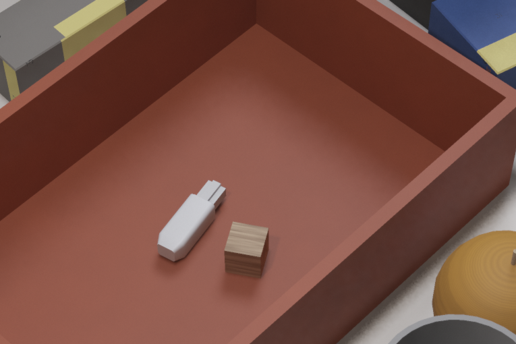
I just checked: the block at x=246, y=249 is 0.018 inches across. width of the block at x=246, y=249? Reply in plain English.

I think there's been a mix-up: it looks like 1 inch, not 0.018 inches.

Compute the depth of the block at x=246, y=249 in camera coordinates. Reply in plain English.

I'd estimate 32 inches.

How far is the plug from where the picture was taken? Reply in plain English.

I'd estimate 33 inches.

